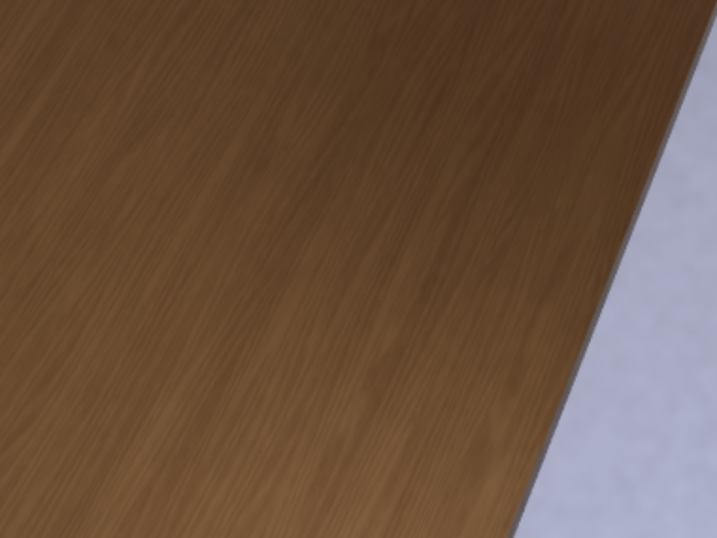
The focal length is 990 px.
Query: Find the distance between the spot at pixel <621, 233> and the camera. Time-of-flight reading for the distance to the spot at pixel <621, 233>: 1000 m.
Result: Roughly 1020 millimeters. The 1000 m figure must have the wrong number or unit.
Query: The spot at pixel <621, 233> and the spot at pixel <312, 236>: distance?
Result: Roughly 327 millimeters.
